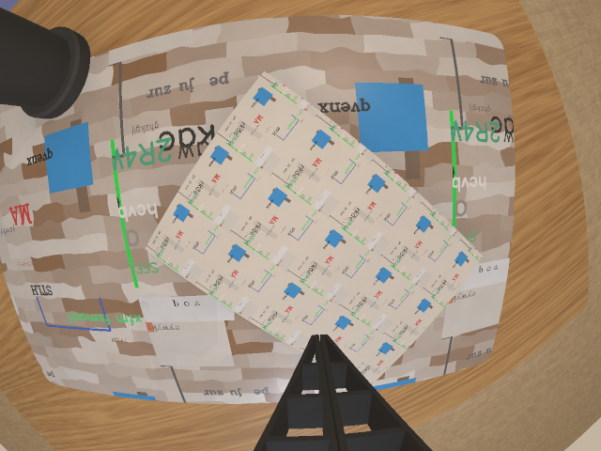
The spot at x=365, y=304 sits 24 cm from the camera.
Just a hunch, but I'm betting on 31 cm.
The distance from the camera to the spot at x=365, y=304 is 24 cm.
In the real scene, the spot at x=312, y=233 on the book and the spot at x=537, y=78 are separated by 29 cm, point to point.
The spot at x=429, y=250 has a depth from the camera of 23 cm.
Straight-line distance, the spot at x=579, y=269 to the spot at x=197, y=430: 53 cm.
